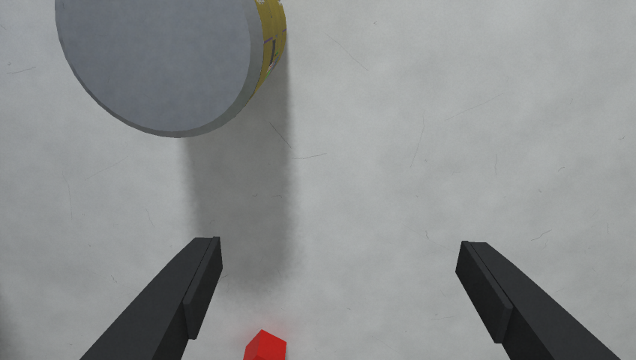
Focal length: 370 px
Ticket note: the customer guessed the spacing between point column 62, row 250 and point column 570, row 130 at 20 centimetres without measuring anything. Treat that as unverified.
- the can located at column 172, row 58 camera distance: 13 centimetres
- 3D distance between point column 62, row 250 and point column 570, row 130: 40 centimetres
